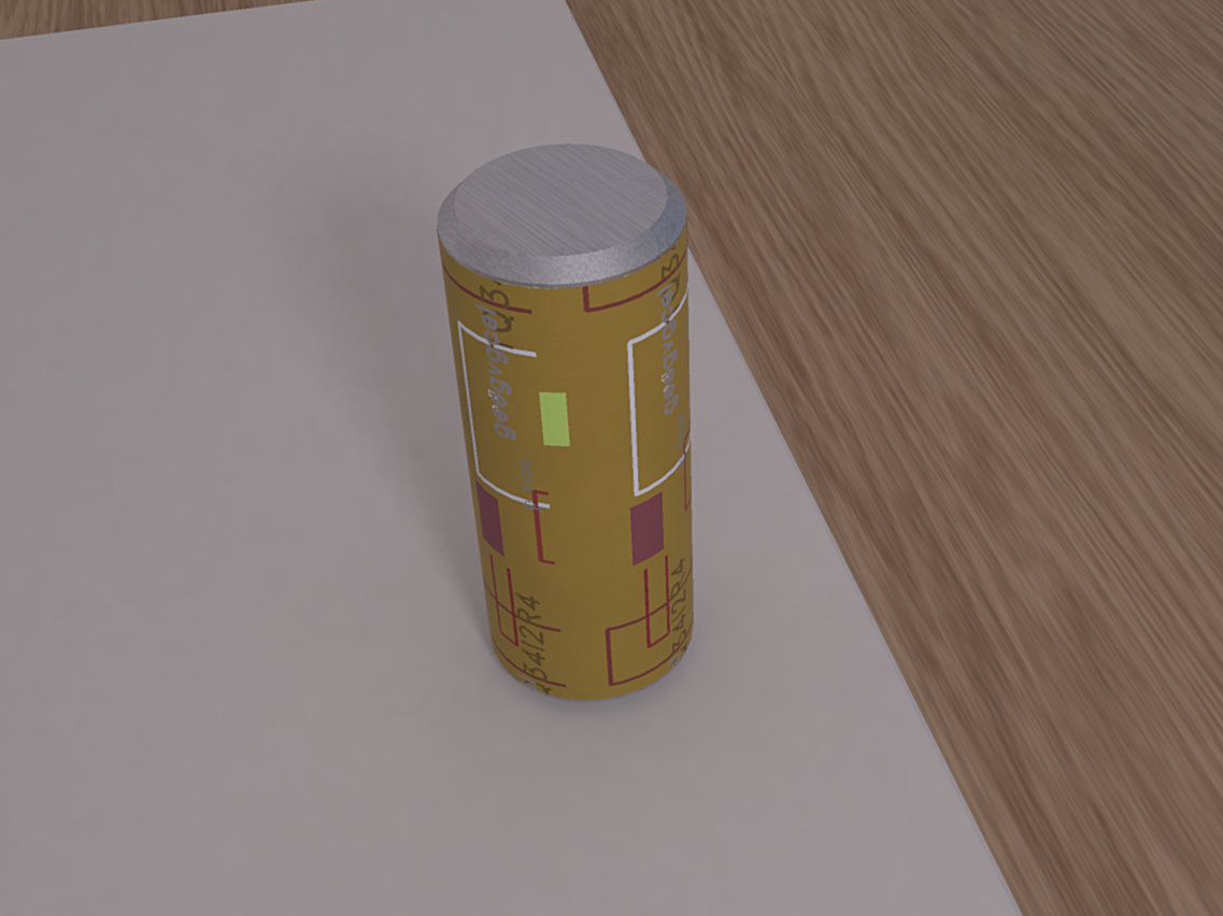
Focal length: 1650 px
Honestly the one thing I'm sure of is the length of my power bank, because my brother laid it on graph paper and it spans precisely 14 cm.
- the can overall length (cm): 13.8
